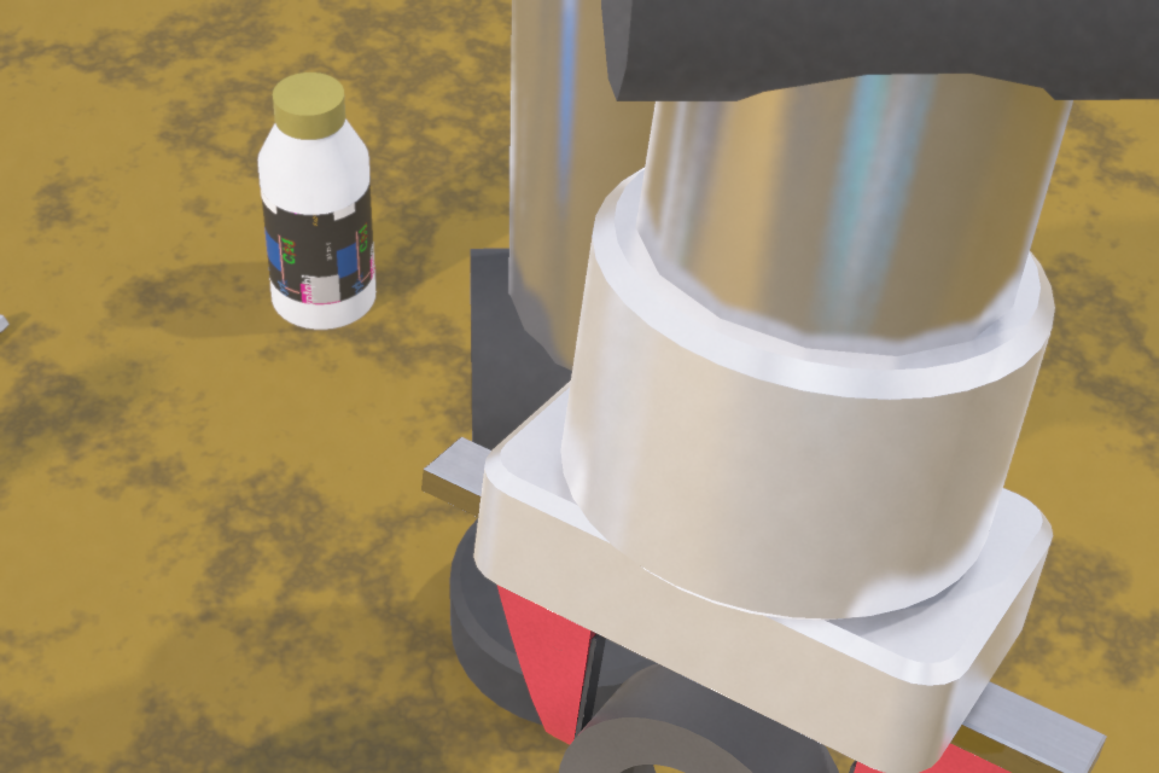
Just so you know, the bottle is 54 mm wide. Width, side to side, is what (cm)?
5.4

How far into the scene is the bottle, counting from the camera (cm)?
102.5

